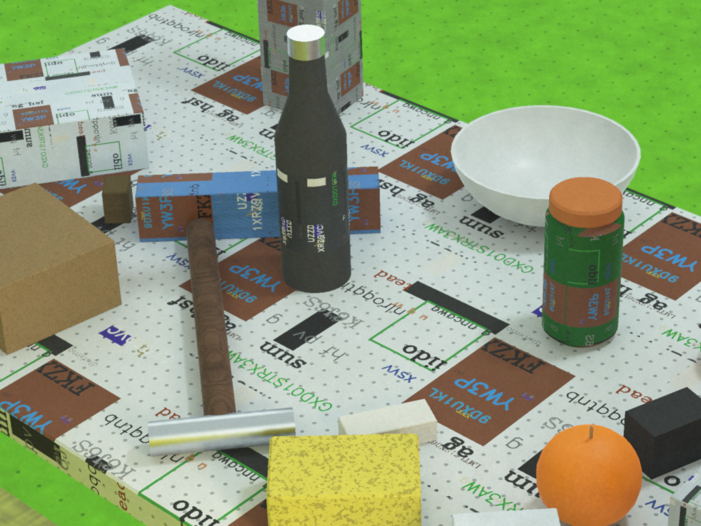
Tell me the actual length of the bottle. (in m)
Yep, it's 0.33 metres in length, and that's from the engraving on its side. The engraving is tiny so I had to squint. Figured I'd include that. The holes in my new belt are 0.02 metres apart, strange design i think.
0.33 metres
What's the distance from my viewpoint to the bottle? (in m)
approximately 2.13 metres
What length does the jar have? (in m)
approximately 0.19 metres
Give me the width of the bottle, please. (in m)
approximately 0.08 metres
